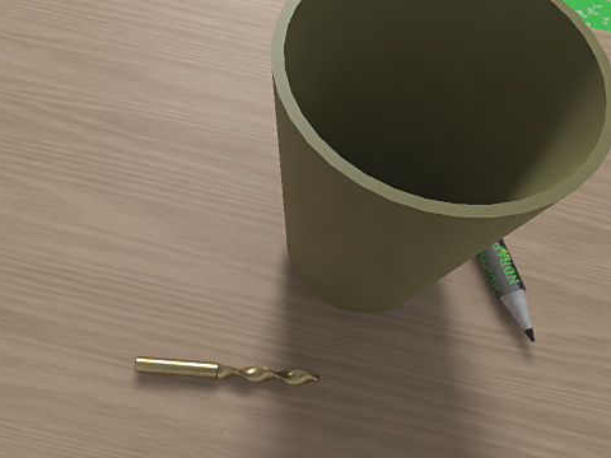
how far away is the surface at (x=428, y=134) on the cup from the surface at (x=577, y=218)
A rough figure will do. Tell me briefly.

9 centimetres or so.

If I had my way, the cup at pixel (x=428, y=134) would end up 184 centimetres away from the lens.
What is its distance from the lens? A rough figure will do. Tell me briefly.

About 20 centimetres.

